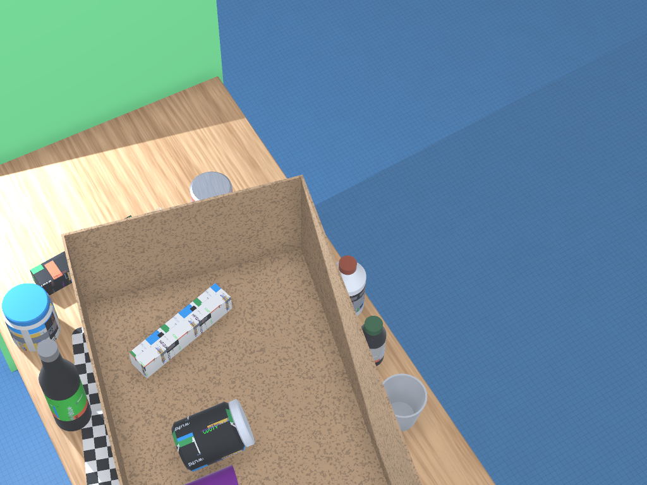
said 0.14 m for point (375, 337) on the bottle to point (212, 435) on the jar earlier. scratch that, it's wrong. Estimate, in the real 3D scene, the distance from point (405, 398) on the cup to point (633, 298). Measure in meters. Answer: Roughly 1.17 m.
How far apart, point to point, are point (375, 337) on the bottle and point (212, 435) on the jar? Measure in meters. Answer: Roughly 0.31 m.
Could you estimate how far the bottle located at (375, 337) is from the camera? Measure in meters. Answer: Roughly 1.88 m.
